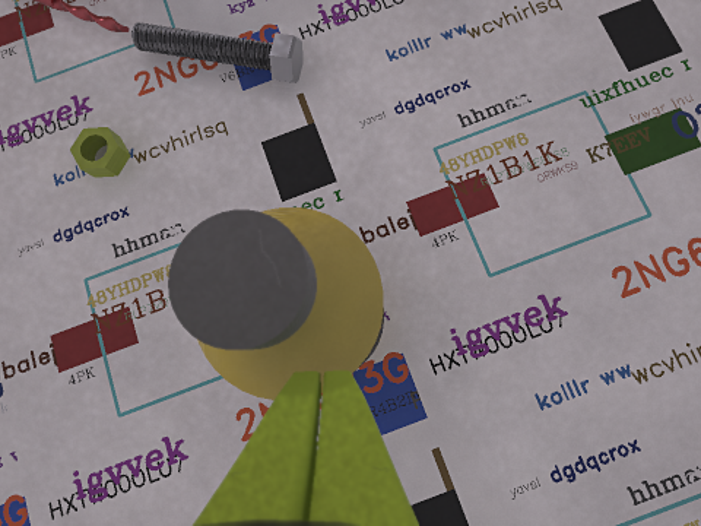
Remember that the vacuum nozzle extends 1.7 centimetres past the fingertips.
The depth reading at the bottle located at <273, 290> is 9.3 centimetres.
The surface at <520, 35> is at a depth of 27.2 centimetres.
